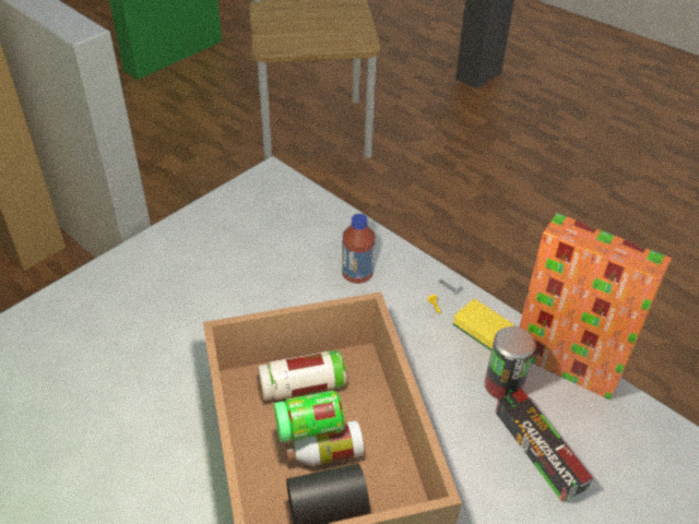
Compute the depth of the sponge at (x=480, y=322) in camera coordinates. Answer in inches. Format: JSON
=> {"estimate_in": 56}
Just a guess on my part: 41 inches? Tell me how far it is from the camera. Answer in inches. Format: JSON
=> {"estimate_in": 56}
